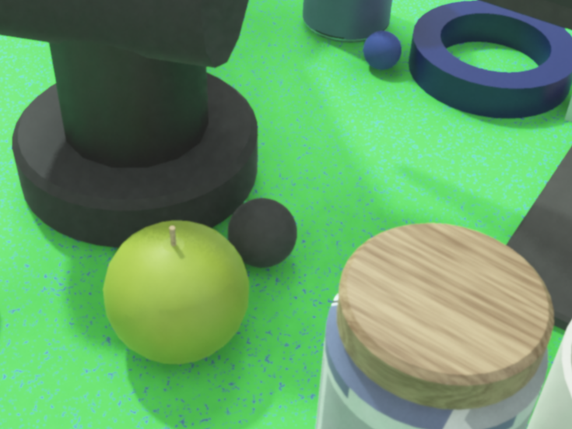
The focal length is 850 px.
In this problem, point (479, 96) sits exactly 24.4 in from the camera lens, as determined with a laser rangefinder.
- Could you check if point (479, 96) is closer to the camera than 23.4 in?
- no
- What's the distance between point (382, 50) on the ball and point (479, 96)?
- The segment joining point (382, 50) on the ball and point (479, 96) has a length of 3.3 in.
